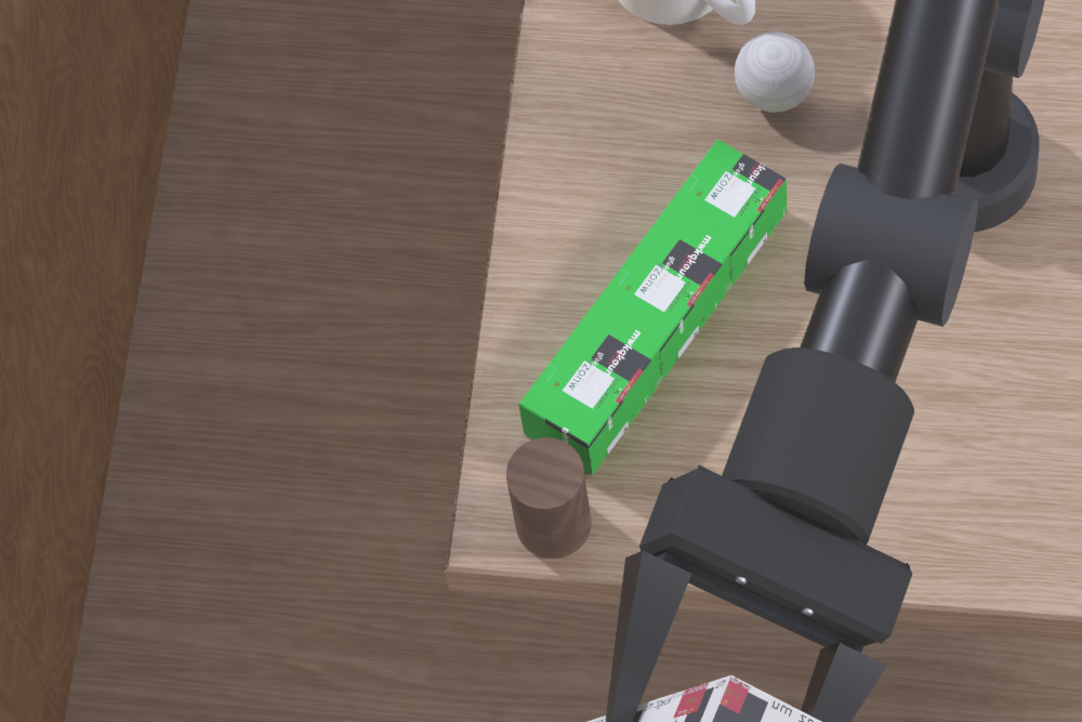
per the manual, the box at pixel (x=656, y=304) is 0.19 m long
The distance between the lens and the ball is 2.24 m.
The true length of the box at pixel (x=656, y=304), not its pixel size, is 0.19 m.
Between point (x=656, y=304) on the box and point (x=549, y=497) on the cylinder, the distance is 0.13 m.
